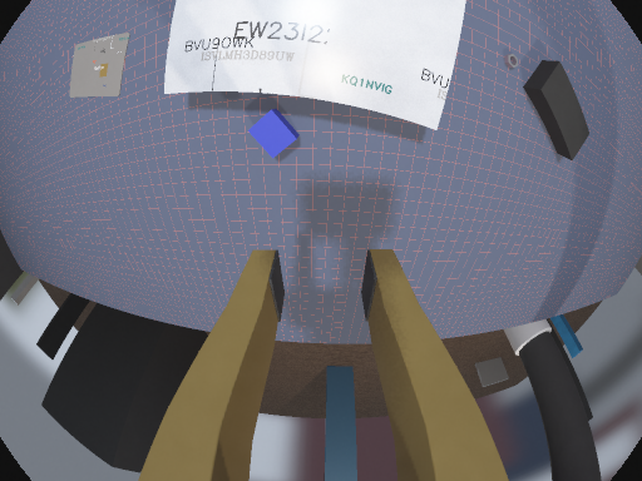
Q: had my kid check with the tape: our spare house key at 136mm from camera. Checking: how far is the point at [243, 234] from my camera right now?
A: 184mm
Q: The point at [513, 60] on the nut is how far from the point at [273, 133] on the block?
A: 180mm
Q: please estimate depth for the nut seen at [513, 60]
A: 90mm
